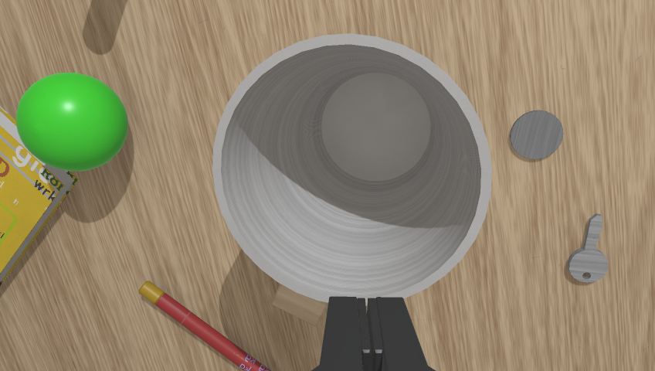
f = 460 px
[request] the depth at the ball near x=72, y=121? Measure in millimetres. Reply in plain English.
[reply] I'd say 221 millimetres.
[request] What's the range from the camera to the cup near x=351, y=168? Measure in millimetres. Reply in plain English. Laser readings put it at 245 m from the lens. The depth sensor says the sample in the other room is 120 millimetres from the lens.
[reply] It looks closer to 245 millimetres, so I'd double-check that 245 m.
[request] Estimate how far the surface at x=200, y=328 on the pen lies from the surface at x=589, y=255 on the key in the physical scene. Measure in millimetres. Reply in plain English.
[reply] Approximately 228 millimetres.
